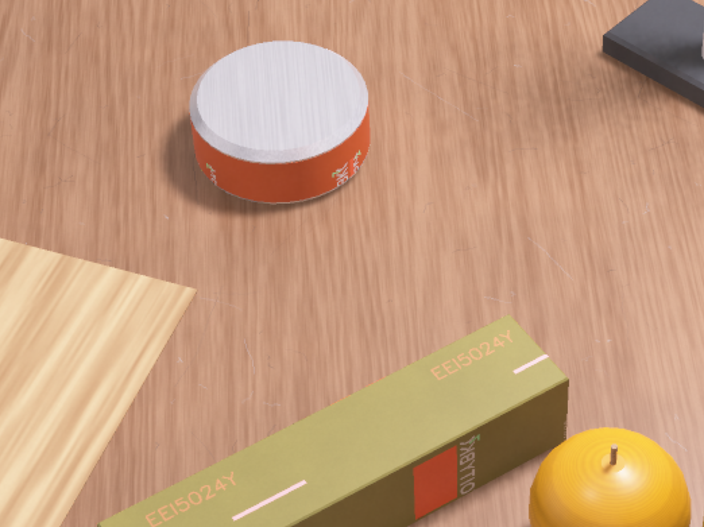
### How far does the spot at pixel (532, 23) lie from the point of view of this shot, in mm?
roughly 1048 millimetres

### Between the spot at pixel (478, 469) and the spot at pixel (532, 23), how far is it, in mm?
roughly 298 millimetres

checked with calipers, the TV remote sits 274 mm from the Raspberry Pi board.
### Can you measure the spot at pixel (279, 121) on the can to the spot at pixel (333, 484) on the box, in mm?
roughly 217 millimetres

